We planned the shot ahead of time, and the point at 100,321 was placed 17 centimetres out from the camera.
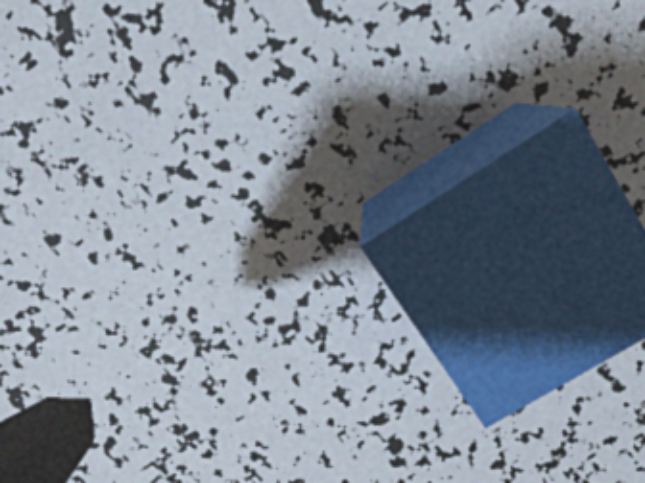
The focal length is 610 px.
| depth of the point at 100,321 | 17 centimetres |
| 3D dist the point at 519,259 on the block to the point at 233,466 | 11 centimetres |
